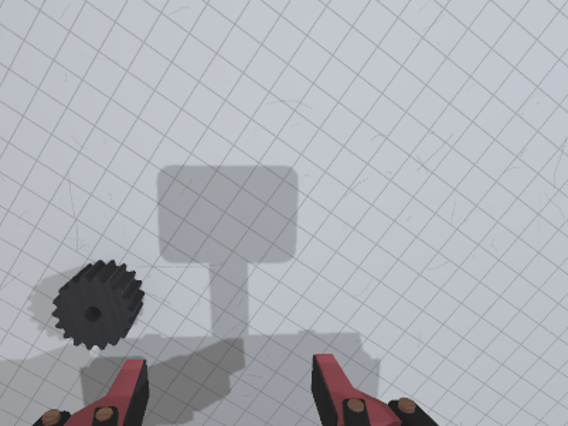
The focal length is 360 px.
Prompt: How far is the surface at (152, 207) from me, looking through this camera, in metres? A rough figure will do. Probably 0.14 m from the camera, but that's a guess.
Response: approximately 0.15 m

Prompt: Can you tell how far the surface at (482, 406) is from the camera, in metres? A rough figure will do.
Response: approximately 0.19 m

